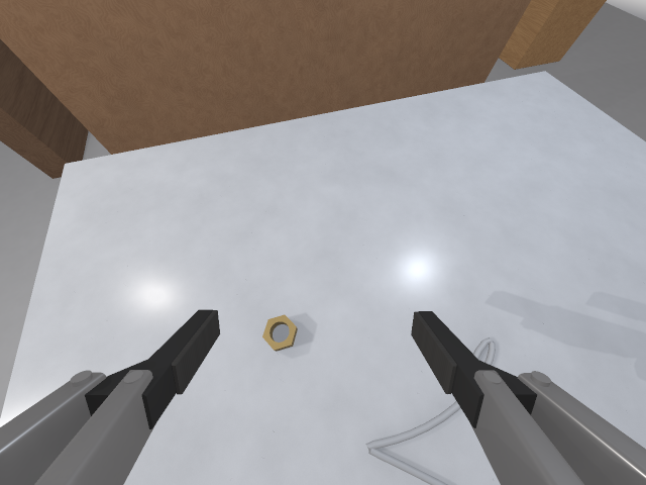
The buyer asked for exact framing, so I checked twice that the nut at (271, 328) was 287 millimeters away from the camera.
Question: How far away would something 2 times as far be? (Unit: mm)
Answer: 574 millimeters

